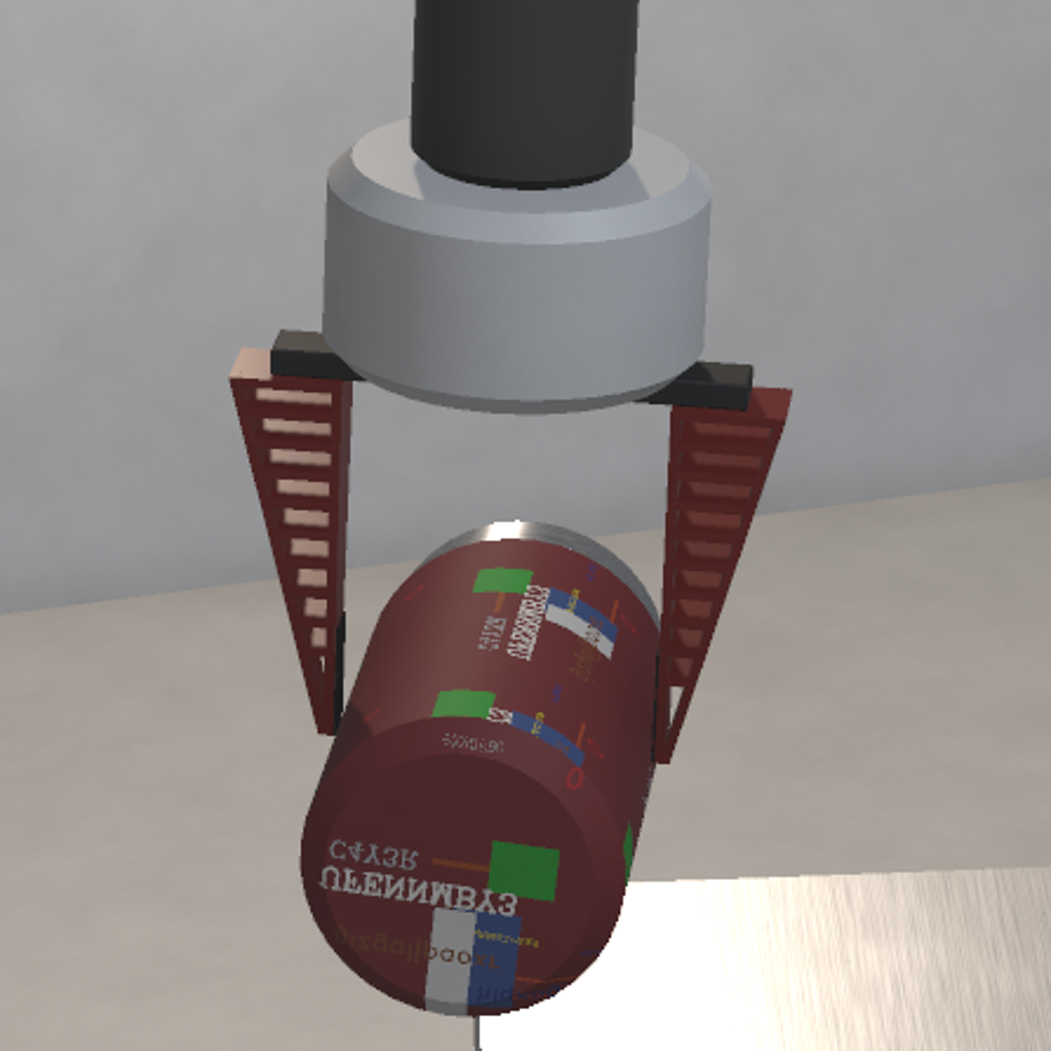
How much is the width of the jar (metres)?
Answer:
Maybe 0.07 m.
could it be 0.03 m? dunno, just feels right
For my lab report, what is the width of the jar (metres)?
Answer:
0.07 m
